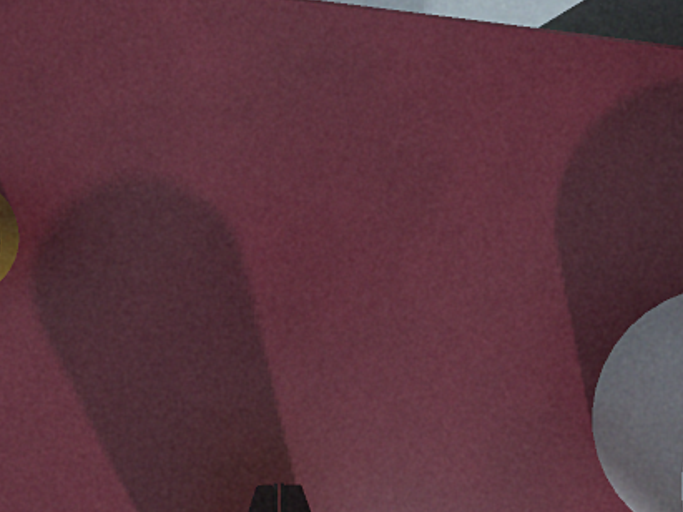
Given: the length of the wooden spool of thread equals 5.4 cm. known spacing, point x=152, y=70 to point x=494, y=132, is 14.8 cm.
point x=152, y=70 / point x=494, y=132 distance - 14.8 cm
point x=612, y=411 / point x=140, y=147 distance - 22.4 cm
